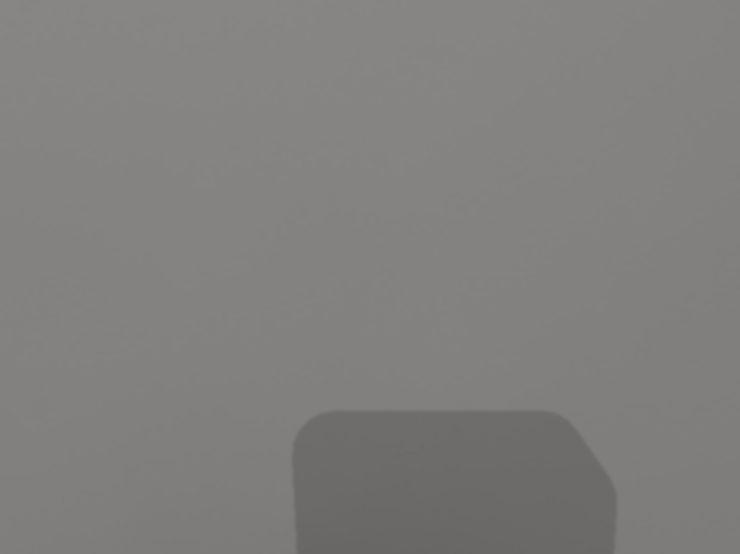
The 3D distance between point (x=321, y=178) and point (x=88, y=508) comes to 49mm.
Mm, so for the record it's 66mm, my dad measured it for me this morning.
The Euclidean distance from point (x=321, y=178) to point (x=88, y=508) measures 66mm.
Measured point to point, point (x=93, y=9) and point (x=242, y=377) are 58mm apart.
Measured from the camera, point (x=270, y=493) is 168mm away.
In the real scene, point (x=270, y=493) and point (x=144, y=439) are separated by 22mm, point to point.
